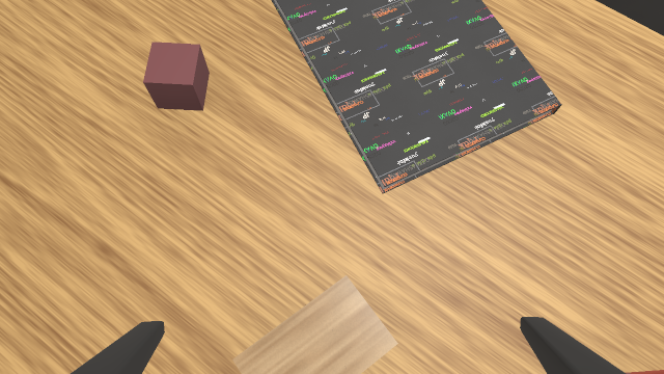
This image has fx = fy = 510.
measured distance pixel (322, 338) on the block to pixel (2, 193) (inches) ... 8.4
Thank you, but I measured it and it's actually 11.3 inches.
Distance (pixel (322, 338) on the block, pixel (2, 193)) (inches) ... 11.3
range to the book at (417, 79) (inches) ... 17.3
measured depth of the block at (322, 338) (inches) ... 12.5
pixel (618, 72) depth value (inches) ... 18.4
